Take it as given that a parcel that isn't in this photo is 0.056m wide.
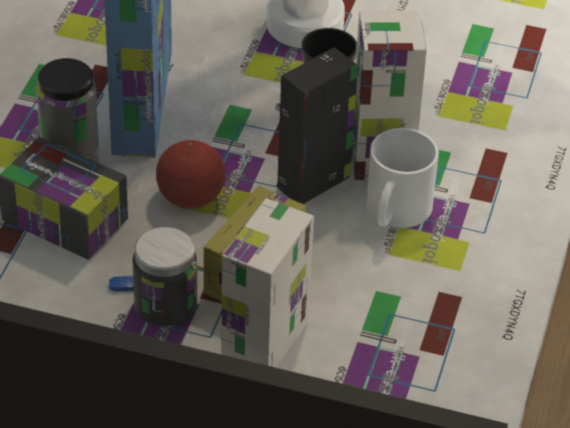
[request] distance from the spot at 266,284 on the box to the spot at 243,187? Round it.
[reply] ~0.3m
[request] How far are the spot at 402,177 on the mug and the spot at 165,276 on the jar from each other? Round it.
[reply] ~0.3m
